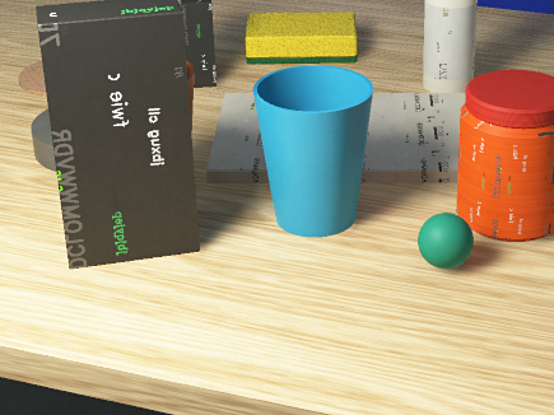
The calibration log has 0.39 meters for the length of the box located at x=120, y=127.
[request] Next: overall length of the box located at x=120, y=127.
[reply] That's given as 0.39 meters.
